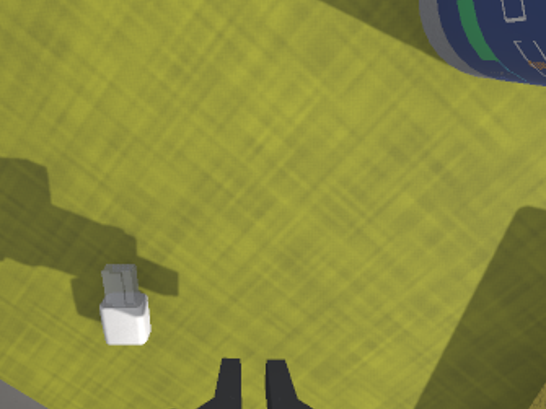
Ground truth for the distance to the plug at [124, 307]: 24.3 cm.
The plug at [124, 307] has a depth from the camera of 24.3 cm.
